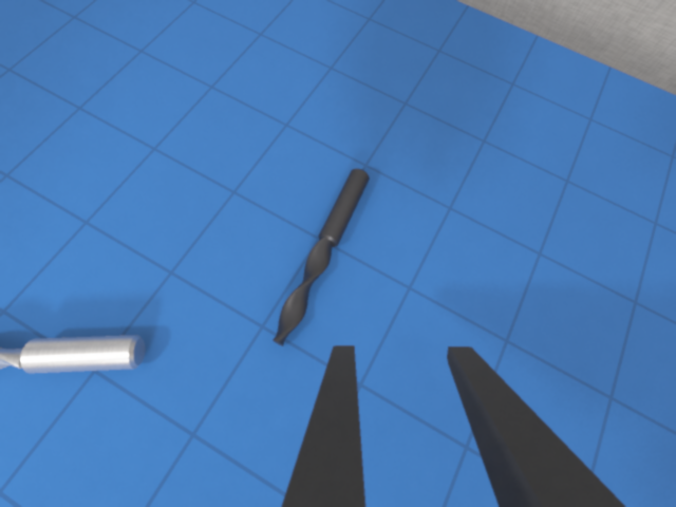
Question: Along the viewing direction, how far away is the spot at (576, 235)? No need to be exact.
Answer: 17cm.

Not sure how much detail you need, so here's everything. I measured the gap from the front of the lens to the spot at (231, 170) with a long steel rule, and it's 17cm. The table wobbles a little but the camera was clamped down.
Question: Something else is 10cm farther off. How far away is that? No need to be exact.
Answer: 27cm.

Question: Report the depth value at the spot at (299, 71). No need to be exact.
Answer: 19cm.

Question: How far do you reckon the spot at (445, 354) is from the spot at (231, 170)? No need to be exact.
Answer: 12cm.

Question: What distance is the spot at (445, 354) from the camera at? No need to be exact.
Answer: 15cm.

